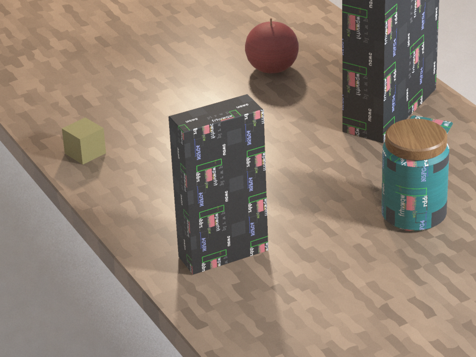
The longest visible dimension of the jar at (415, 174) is 0.13 m.
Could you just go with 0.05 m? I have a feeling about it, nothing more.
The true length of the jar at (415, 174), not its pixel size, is 0.13 m.
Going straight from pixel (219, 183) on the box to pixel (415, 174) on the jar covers 0.22 m.
